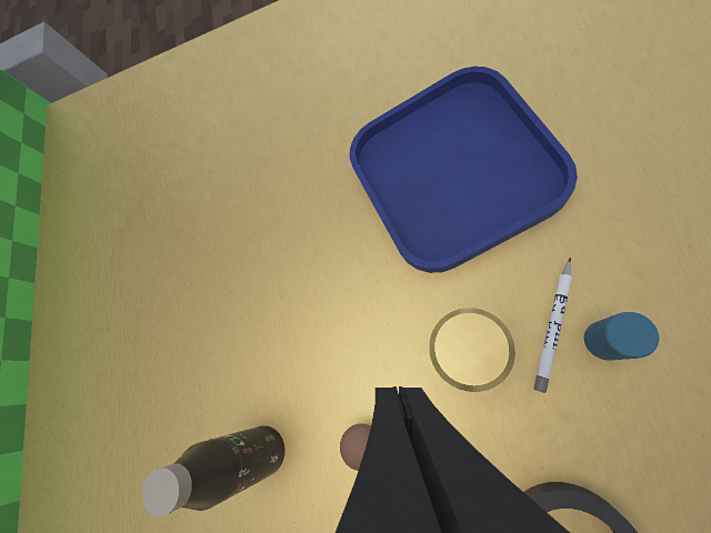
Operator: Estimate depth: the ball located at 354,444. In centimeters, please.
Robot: 33.2 centimeters or so.
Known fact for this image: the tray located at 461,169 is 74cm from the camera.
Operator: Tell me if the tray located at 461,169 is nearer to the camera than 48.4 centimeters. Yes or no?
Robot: no
